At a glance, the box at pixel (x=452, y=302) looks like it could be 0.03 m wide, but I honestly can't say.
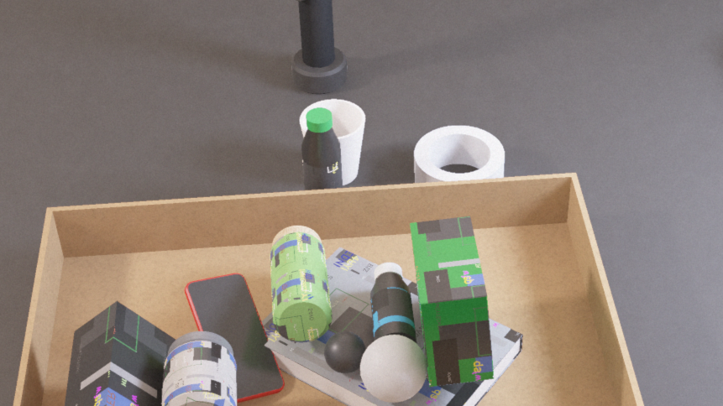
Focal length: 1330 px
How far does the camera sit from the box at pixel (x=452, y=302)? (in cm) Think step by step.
Real size ≈ 6.4 cm
Edge pixels: (419, 305), (486, 296)
Apparent size = √((486 - 419)² + (305 - 296)²) = 68 px
Distance = focal length · real size / apparent size = 1330 · 6.4 / 68 = 125.2 cm
